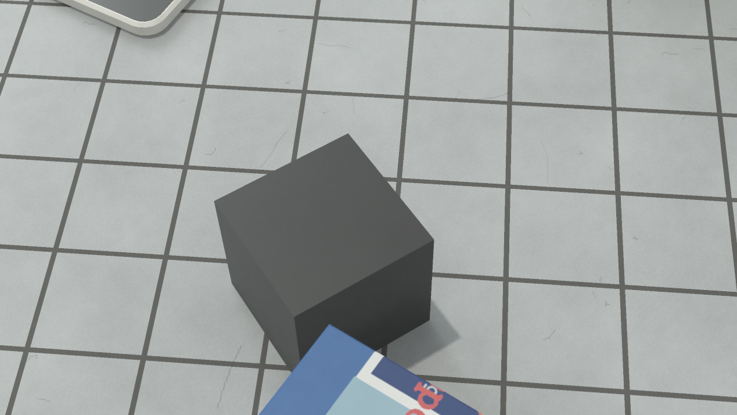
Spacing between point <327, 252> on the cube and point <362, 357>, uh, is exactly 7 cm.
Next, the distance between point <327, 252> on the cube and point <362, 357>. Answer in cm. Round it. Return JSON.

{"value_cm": 7}

